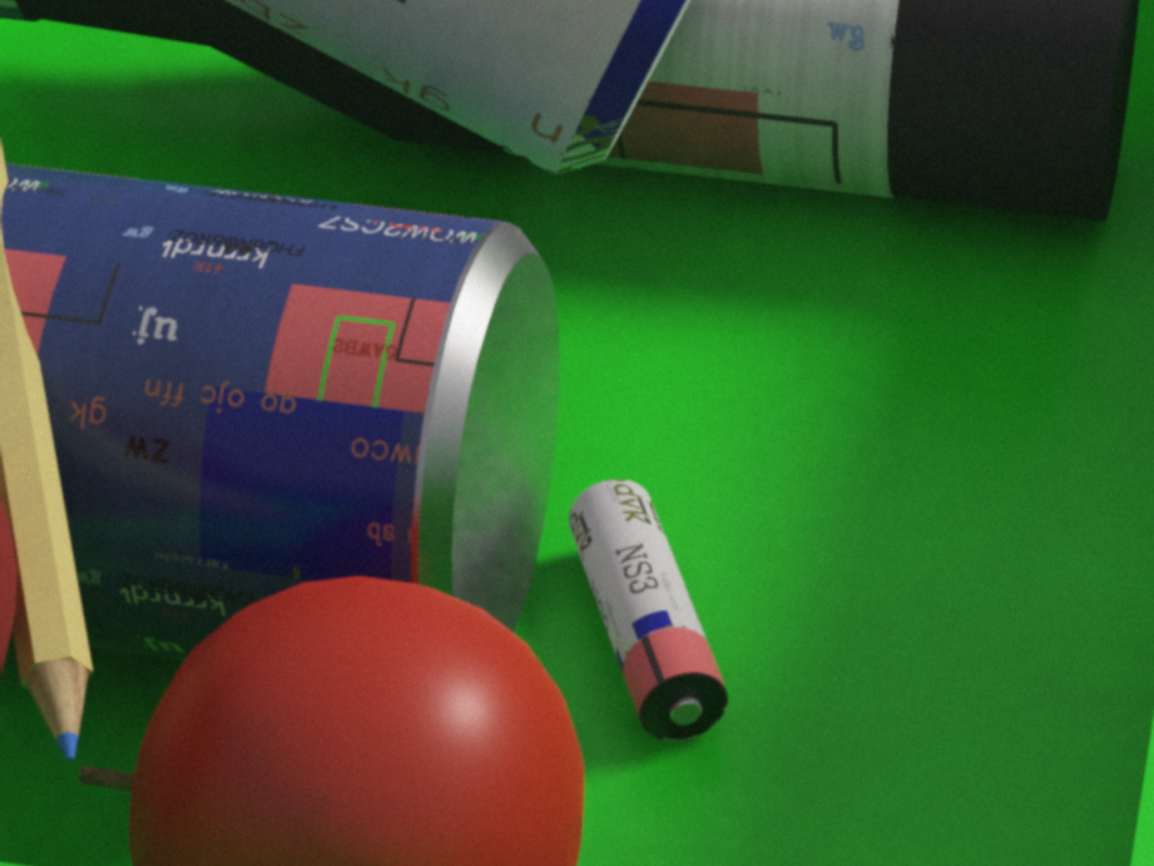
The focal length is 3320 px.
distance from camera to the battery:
524 millimetres
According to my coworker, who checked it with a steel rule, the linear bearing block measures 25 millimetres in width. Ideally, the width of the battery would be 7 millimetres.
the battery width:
14 millimetres
